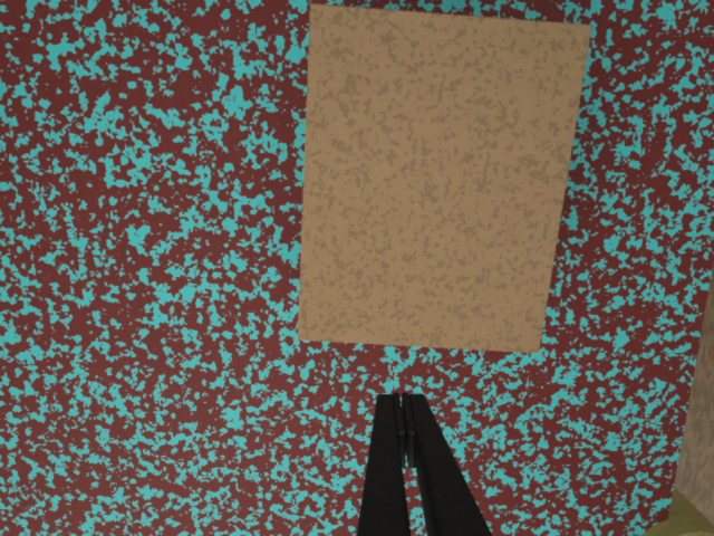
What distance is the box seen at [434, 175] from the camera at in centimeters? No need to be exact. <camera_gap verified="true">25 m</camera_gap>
I think there's been a mix-up: it looks like 25 cm, not 25 m.
